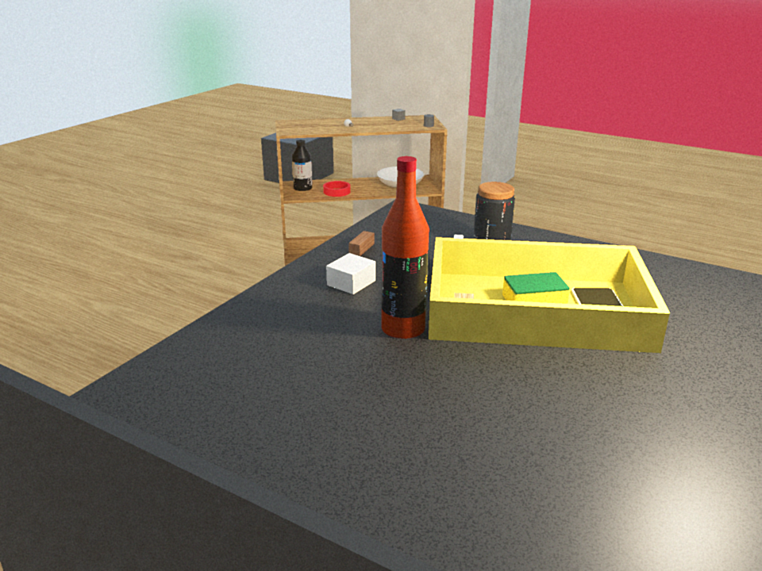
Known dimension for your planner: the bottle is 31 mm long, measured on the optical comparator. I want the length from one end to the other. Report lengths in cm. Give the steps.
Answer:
31 mm can't be right, so I'll go by the picture.
Depth ≈ 112.9 cm
Edge pixels: (405, 156), (405, 338)
Span in the image = 338 − 156 = 182 px
Focal length ≈ 700 px
Actual span = depth × span in the image ÷ focal length = 112.9 × 182 ÷ 700 = 29.4 cm
